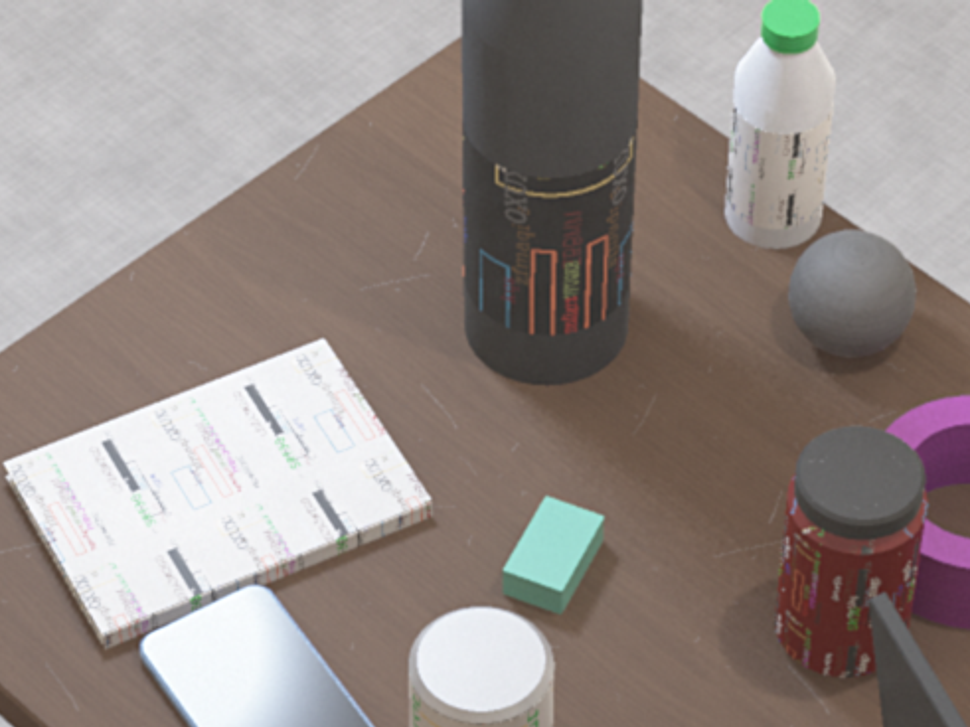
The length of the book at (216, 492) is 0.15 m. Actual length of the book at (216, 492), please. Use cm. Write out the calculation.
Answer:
Actual span = 15.0 cm, as given
So the length is 15.0 cm.
